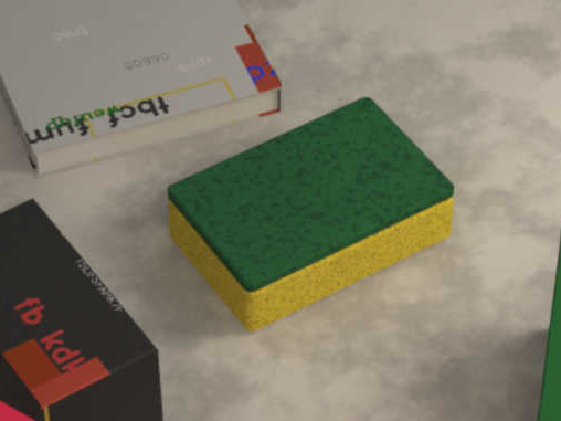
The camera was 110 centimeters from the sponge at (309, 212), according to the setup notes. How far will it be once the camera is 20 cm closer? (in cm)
90
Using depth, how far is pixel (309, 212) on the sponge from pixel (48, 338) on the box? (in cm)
19.2
